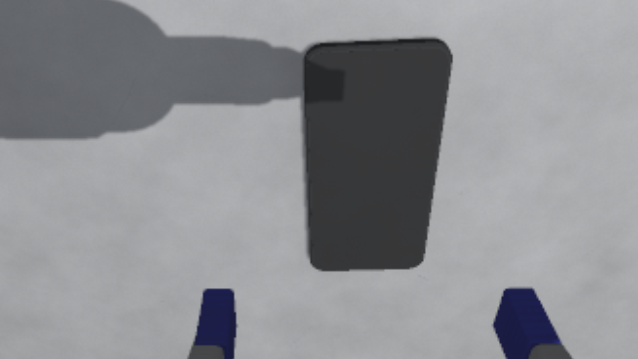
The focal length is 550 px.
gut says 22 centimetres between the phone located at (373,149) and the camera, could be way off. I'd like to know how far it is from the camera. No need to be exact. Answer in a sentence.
That's 29 centimetres.
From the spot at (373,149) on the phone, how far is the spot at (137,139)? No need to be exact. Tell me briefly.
Somewhere around 13 centimetres.
